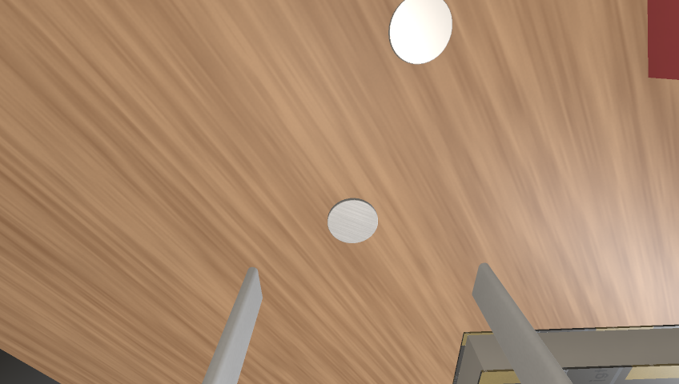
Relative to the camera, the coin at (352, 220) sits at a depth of 12 cm.
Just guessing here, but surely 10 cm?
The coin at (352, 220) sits 12 cm from the camera.
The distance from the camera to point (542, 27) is 9 cm.
